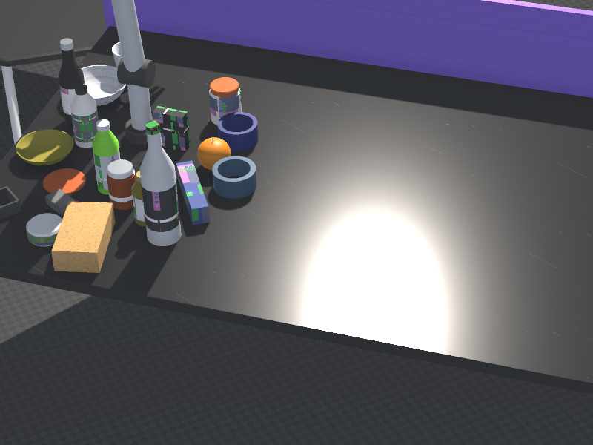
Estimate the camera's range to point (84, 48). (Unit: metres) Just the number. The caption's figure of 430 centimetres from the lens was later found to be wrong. 5.09
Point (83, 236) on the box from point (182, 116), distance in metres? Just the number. 0.45
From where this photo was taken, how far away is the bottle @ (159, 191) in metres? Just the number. 3.54
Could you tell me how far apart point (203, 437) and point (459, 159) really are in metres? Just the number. 1.09
